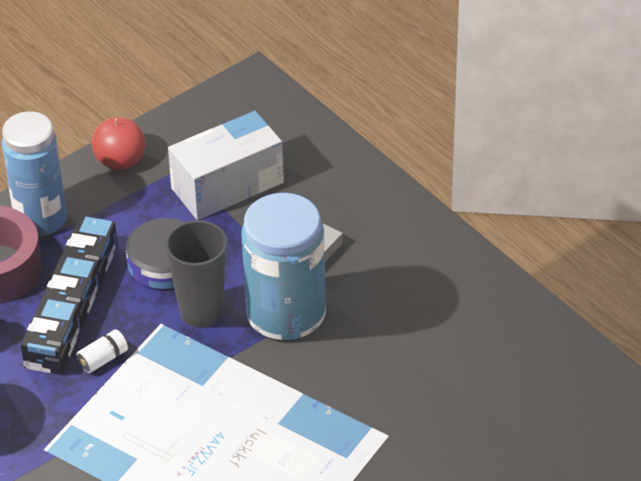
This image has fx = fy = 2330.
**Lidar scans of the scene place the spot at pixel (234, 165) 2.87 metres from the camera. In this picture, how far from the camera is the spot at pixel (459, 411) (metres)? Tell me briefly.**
2.68 metres.

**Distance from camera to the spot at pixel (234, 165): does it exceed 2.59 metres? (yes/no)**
yes

